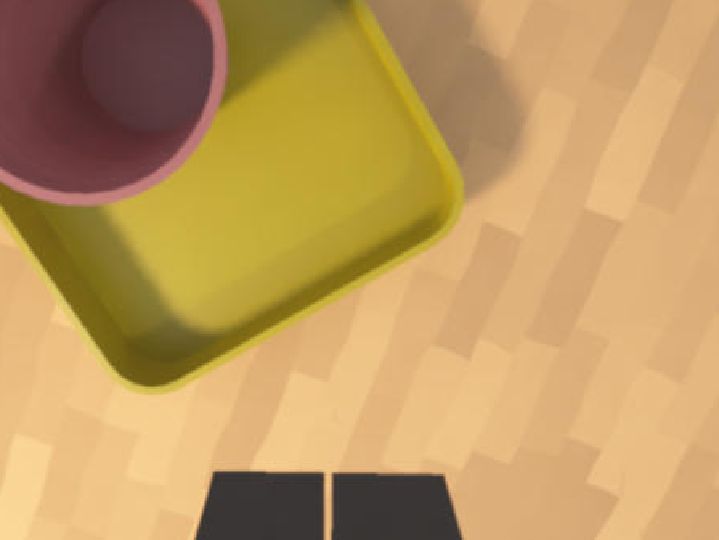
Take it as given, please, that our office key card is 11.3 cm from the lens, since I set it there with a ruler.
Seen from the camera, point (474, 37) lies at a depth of 24.4 cm.
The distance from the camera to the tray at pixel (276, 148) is 24.9 cm.
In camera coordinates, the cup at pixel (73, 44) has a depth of 22.7 cm.
